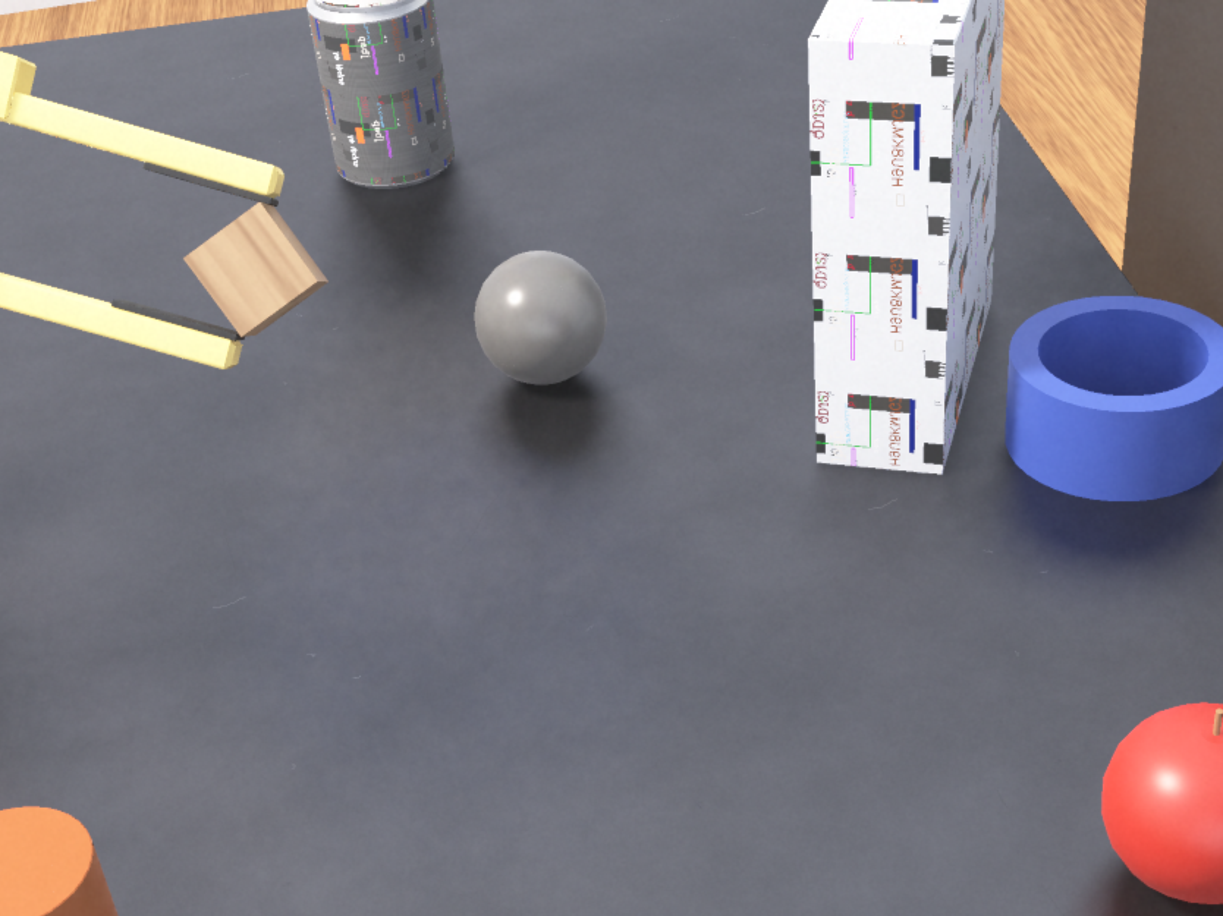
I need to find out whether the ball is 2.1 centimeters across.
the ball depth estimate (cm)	96.1
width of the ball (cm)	6.4
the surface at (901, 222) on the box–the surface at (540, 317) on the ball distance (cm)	20
